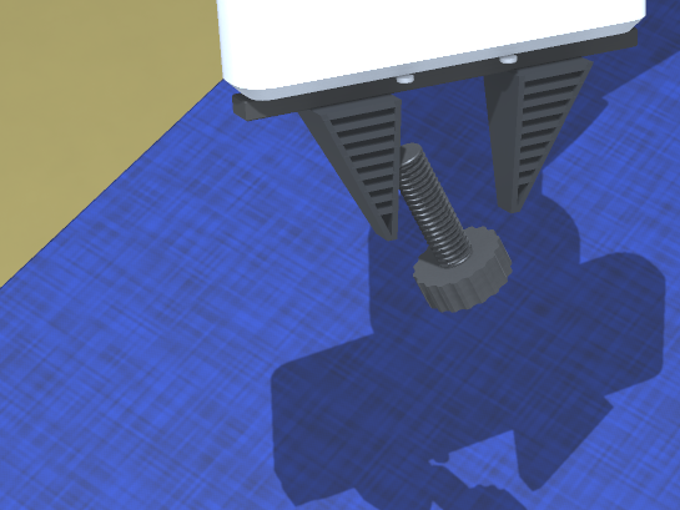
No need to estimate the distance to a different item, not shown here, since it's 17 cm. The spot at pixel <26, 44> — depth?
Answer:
around 204.8 cm
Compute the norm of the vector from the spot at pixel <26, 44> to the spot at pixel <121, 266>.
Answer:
around 126.2 cm
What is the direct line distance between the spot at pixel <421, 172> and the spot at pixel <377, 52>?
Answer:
around 4.4 cm
